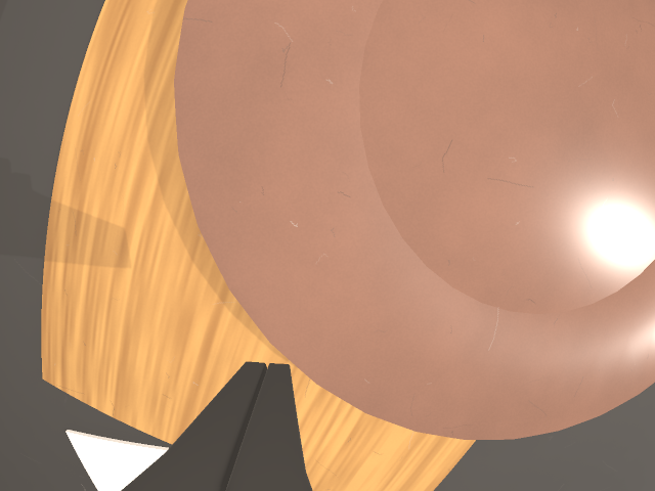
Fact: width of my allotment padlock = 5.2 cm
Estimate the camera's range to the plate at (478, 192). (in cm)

12.6 cm

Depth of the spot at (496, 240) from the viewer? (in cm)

13.1 cm

